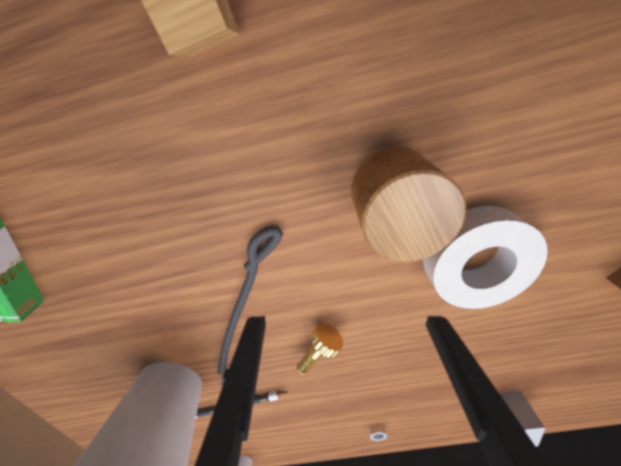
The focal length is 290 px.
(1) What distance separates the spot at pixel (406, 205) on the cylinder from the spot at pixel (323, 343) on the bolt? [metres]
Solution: Approx. 0.121 m.
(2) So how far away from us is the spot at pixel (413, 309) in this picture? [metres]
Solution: Approx. 0.212 m.
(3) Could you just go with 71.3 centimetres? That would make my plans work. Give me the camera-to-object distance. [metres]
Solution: Approx. 0.212 m.
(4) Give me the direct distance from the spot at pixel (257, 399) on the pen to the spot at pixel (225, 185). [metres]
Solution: Approx. 0.201 m.
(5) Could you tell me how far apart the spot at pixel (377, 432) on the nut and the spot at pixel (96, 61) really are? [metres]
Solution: Approx. 0.356 m.
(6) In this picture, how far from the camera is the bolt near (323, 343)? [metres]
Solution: Approx. 0.2 m.
